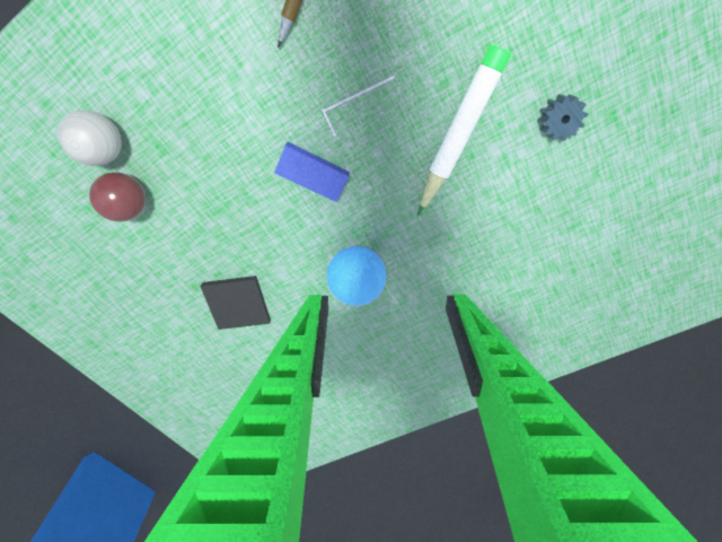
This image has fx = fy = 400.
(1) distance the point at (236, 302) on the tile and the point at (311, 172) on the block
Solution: Around 6.6 inches.
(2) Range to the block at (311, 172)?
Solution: Around 13.6 inches.
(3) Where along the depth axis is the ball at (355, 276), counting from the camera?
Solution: Around 14 inches.
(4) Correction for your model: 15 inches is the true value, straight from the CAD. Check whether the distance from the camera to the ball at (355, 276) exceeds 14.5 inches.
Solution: Yes.
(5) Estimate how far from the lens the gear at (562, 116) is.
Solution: Around 13.6 inches.
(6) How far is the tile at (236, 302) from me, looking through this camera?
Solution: Around 17.9 inches.
